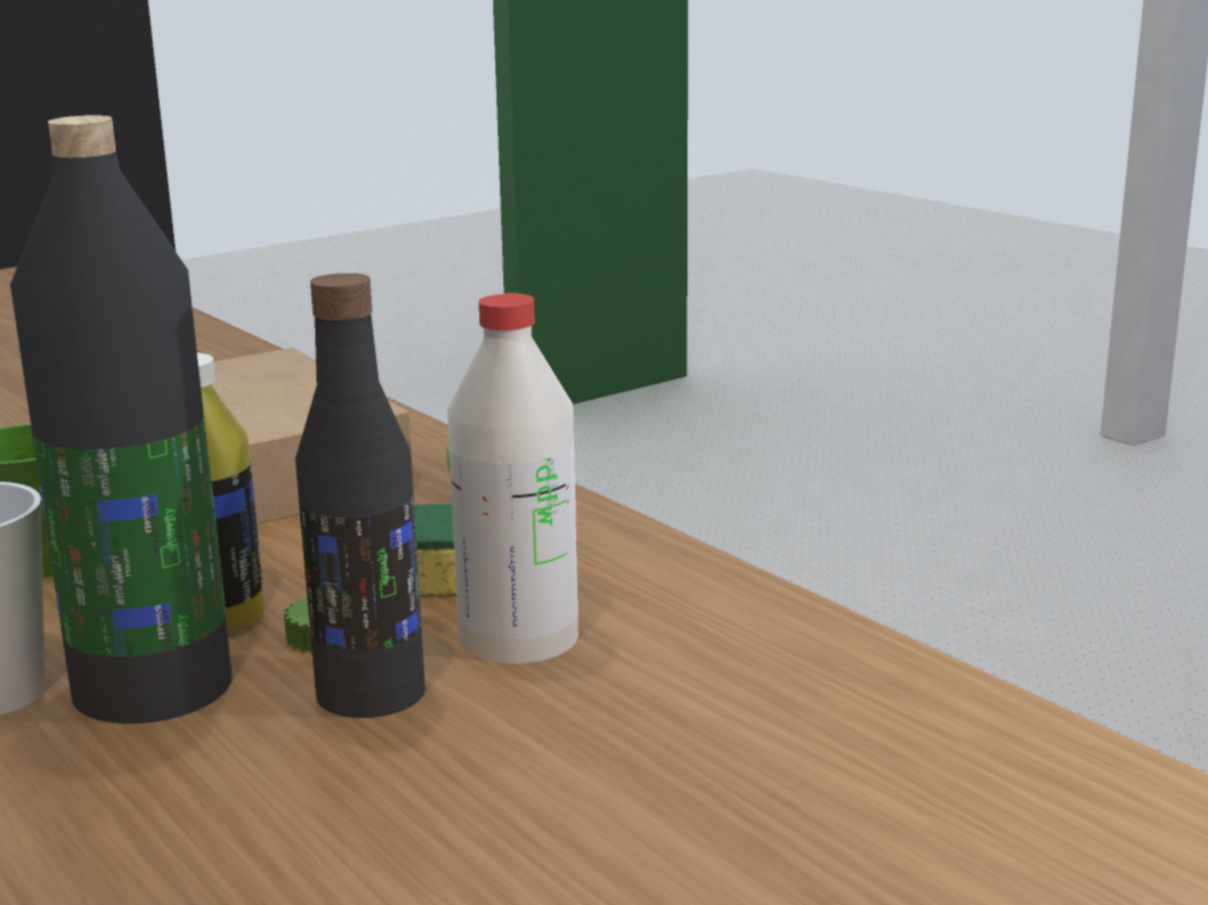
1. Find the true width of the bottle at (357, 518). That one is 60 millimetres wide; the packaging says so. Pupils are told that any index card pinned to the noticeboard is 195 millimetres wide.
60 millimetres
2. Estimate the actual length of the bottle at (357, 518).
240 millimetres
